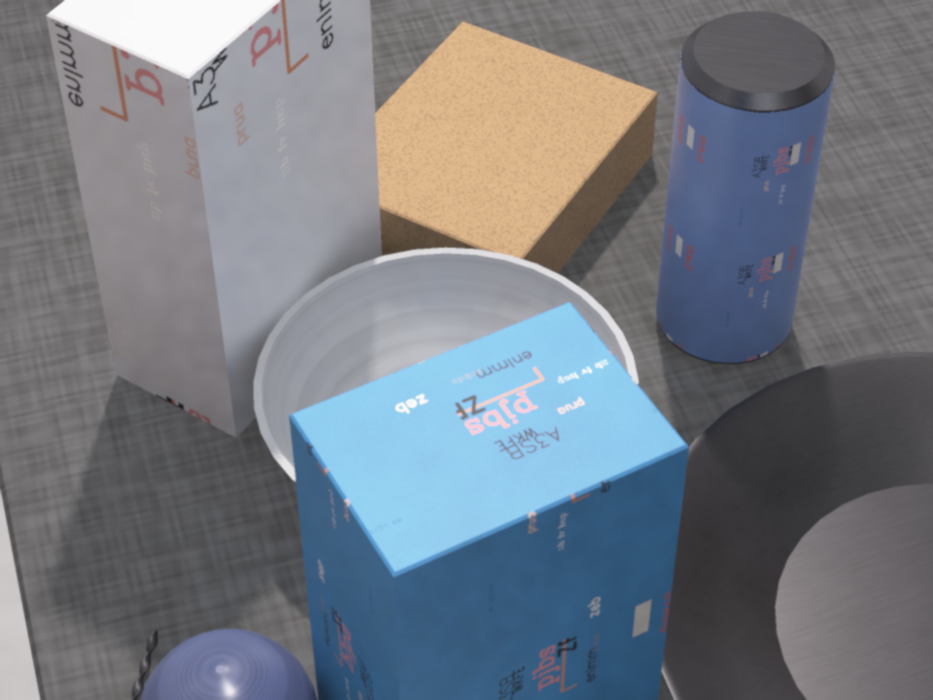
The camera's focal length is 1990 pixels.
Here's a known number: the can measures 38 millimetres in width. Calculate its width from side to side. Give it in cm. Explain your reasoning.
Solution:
Actual span ≈ 3.8 cm (as stated)
So the width is 3.8 cm.
